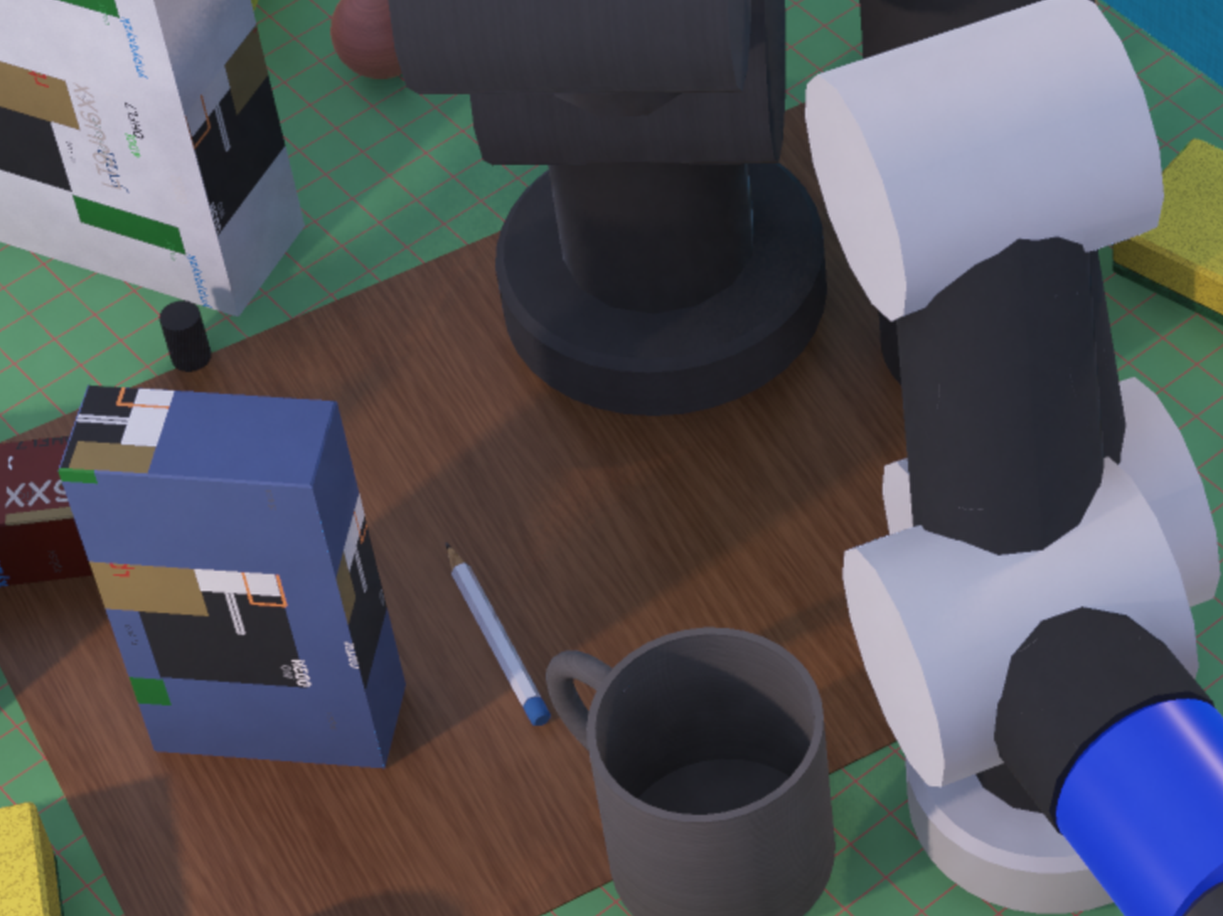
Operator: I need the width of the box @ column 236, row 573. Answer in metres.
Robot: The box @ column 236, row 573: about 0.1 m.
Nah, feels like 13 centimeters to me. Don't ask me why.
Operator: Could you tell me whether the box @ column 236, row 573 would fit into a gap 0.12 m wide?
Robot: Yes.
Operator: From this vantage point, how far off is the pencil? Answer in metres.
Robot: The pencil sits about 1.37 m away.
